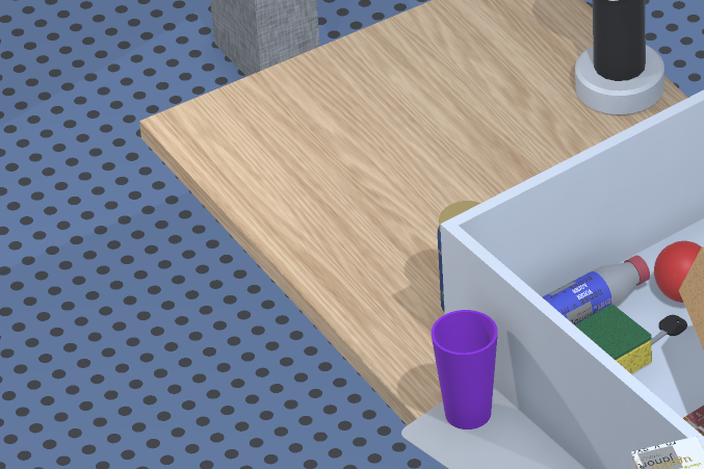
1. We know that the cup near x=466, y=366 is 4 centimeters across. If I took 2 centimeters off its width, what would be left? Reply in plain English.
That comes to 2 centimeters.
